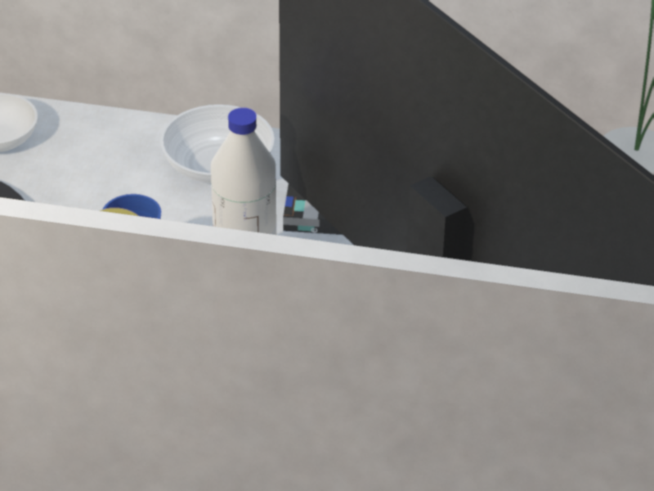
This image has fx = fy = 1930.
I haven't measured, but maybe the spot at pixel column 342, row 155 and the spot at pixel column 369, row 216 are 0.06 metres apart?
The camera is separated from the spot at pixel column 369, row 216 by 1.96 metres.
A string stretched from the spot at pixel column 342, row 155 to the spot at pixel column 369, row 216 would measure 0.07 metres.
